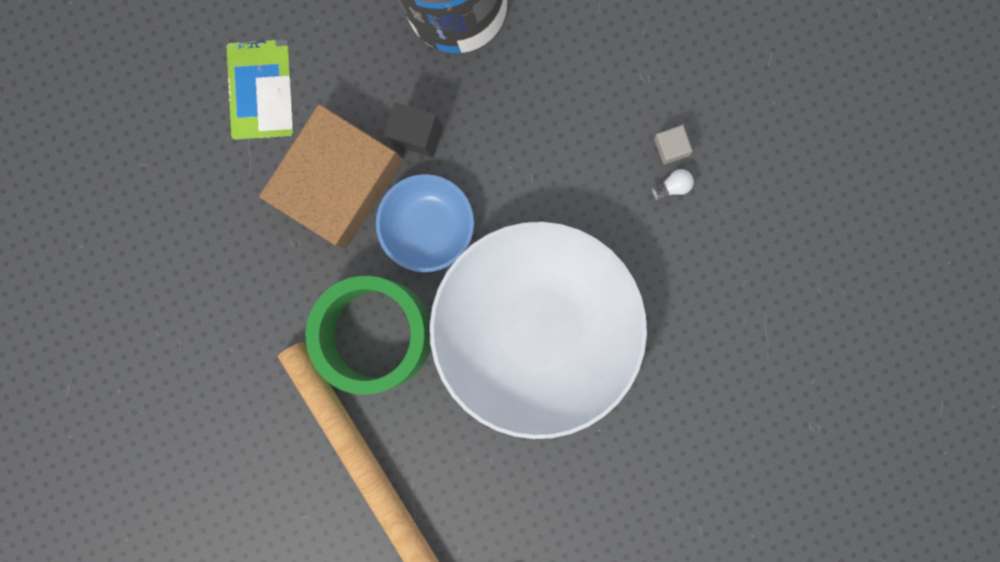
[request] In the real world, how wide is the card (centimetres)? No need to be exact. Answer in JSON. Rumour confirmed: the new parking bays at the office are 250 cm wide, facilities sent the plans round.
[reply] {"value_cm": 5}
